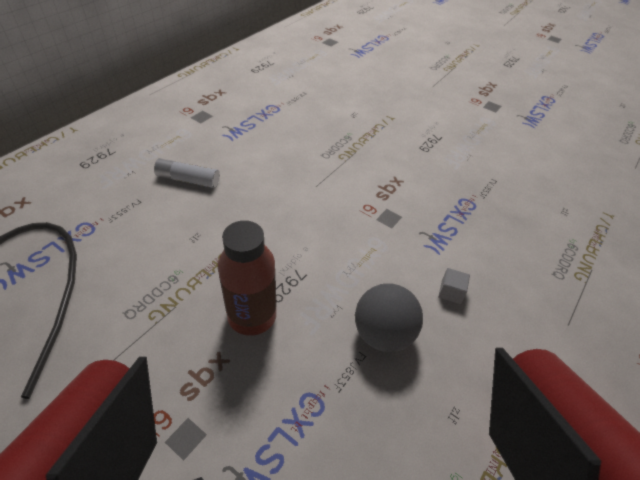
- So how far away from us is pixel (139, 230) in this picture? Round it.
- 46 centimetres
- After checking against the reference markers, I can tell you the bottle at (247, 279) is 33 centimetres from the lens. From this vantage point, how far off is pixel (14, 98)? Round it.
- 57 centimetres
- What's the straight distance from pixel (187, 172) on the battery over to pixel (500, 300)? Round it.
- 35 centimetres
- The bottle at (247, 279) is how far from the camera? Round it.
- 33 centimetres
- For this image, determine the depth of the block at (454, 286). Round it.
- 41 centimetres
